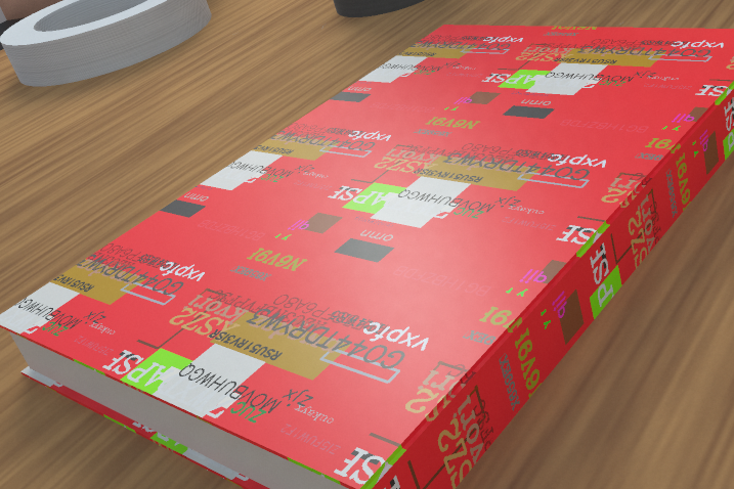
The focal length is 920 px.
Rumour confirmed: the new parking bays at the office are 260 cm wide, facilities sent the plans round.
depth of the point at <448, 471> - 17.3 cm
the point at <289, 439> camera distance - 17.3 cm
